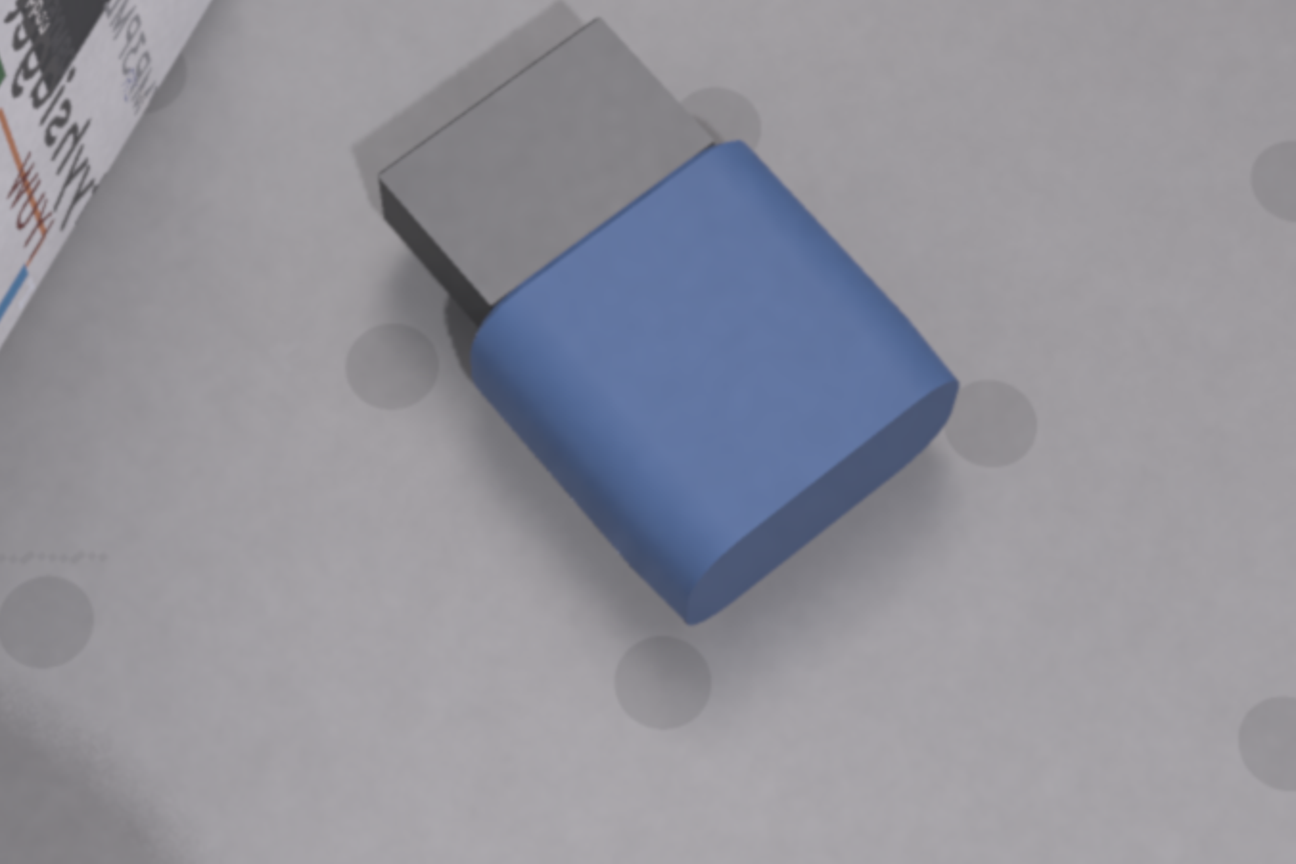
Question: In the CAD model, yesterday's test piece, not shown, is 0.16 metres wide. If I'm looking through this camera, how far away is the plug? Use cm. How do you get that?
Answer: Actual span ≈ 2.7 cm
Edges: (514, 429), (790, 192)
Span in pixels = sqrt((790 - 514)^2 + (429 - 192)^2) = 364 px
Focal length ≈ 3200 px
Distance from the camera = focal length * actual span / span in pixels = 3200 * 2.7 / 364 = 23.7 cm
